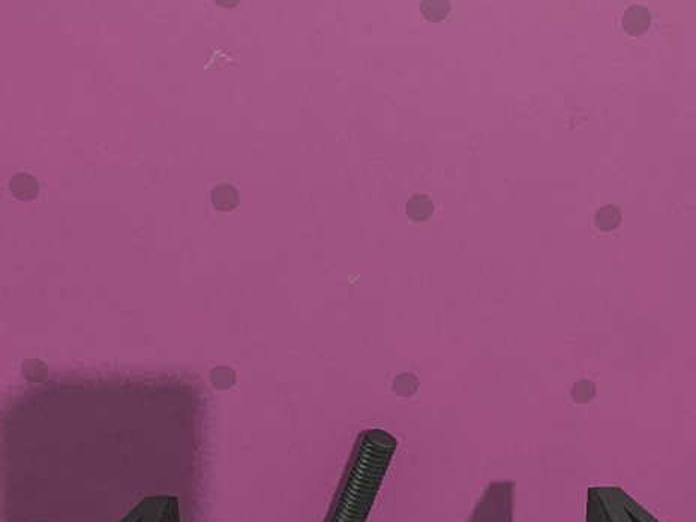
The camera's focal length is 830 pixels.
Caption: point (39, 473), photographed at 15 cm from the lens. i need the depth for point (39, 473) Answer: 15 cm from the camera.
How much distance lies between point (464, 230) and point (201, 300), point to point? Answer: I get 5 cm.
